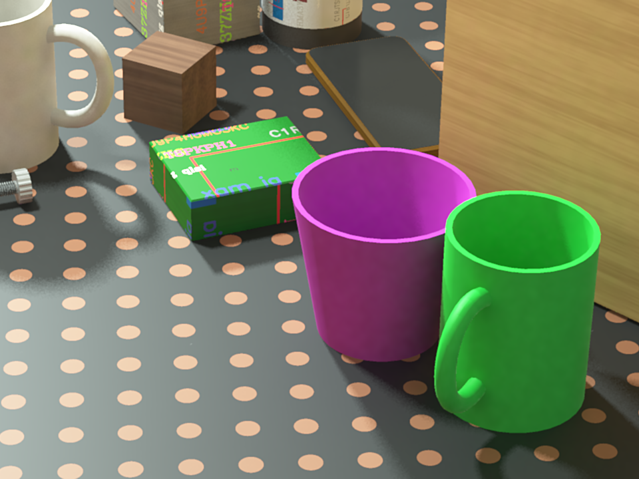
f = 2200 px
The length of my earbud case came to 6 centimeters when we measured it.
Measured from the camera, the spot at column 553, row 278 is 101 centimeters away.
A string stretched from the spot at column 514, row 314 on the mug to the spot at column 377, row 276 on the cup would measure 8 centimeters.
